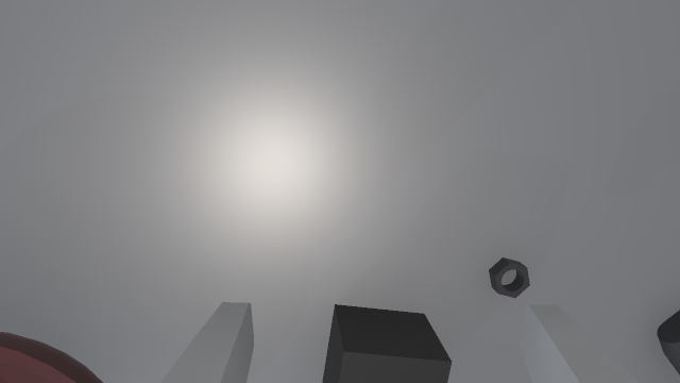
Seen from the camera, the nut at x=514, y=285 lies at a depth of 6 inches.
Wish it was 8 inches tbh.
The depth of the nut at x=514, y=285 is 6 inches.
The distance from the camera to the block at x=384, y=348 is 5 inches.
